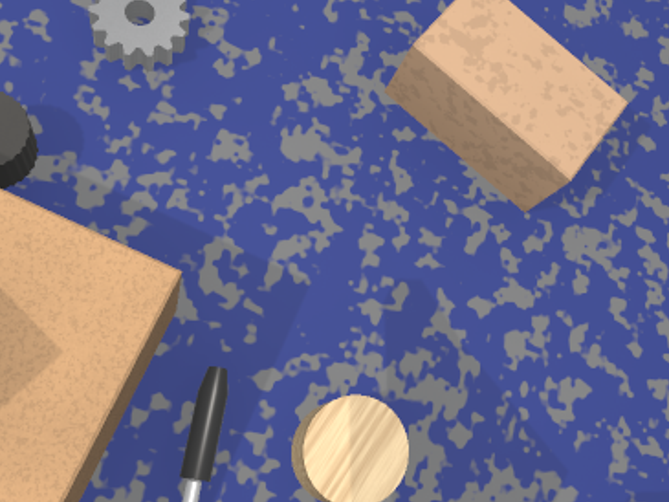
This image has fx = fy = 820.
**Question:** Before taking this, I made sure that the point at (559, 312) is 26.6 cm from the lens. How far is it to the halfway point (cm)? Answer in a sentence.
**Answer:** Going by the figure you gave, it's 13.3 cm.

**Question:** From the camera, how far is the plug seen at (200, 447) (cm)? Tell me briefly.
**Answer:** 22.6 cm from the camera.

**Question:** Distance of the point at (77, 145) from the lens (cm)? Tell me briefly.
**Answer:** 24.7 cm.

